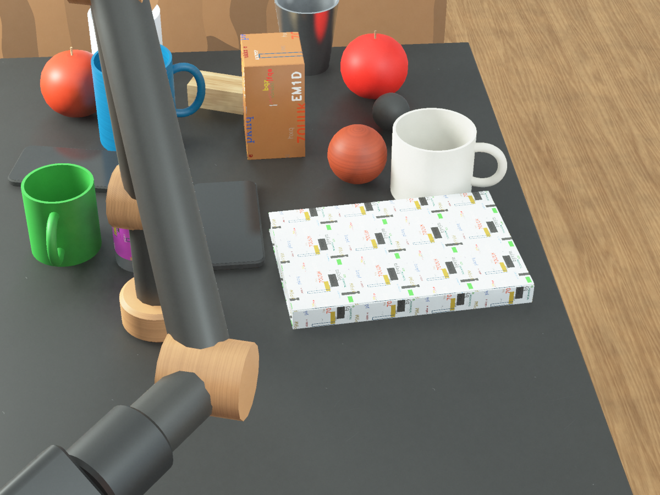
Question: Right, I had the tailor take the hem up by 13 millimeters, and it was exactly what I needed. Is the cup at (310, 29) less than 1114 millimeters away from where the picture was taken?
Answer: no

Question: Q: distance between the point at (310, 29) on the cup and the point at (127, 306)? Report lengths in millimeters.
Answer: 523 millimeters

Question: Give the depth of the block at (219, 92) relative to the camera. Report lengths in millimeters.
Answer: 1534 millimeters

